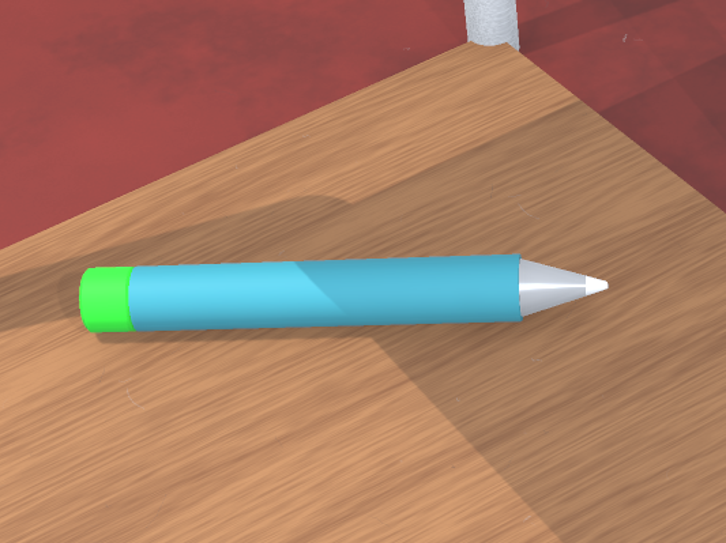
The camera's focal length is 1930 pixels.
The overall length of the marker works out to 14.1 cm.
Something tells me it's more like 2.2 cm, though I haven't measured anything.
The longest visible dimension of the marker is 14.1 cm.
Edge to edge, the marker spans 1.7 cm.
